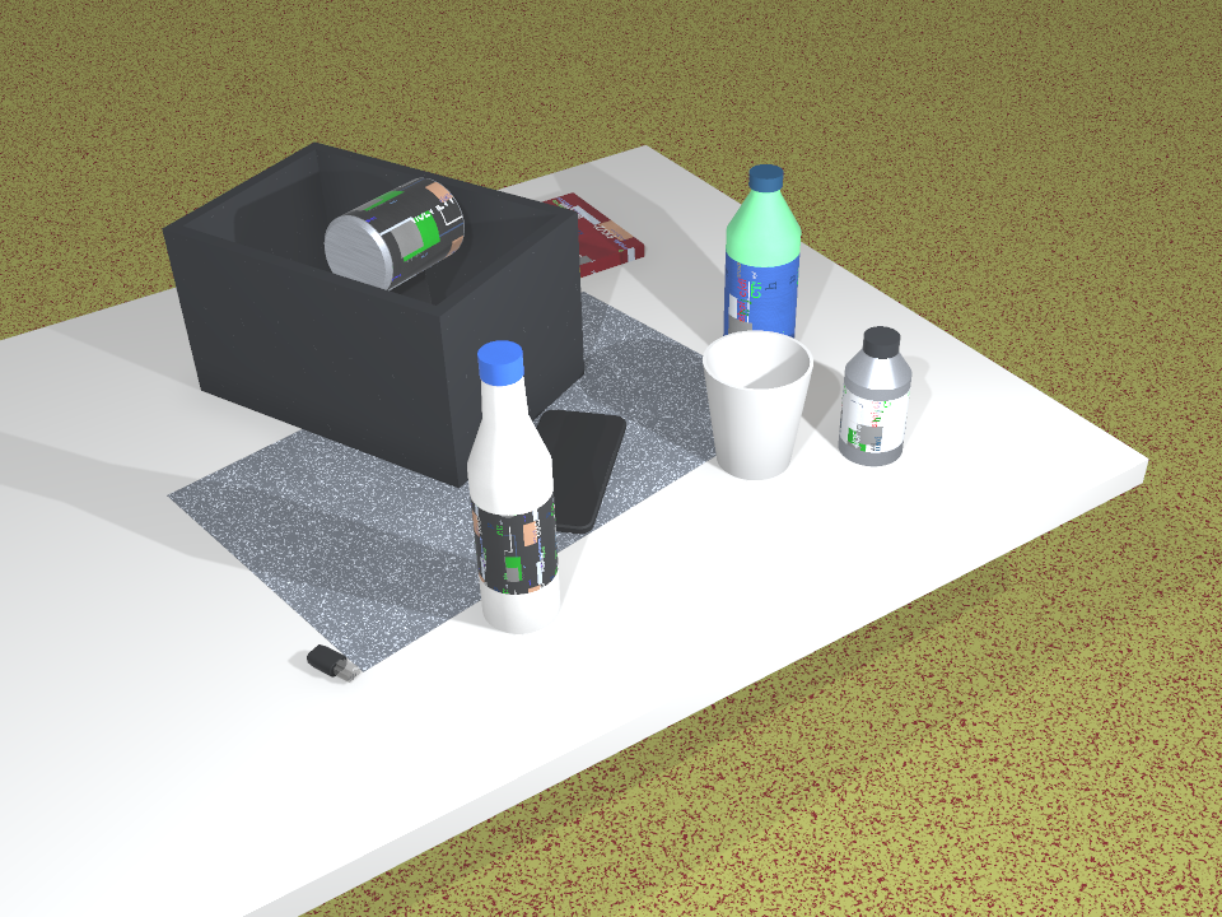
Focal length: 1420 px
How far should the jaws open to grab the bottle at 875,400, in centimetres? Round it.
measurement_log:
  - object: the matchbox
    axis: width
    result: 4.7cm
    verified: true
About 5cm.
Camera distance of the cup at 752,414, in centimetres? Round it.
About 115cm.
